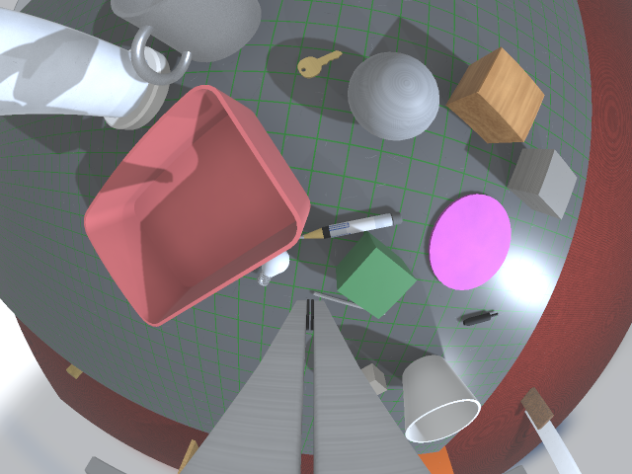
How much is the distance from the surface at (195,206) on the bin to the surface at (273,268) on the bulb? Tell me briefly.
About 9.6 centimeters apart.
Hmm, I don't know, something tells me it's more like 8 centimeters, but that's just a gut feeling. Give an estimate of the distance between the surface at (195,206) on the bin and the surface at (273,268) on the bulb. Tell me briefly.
Just about 9.6 centimeters.
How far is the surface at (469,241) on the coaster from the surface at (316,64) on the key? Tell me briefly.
Close to 21.4 centimeters.
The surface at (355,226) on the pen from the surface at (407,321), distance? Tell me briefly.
It comes to 12.4 centimeters.
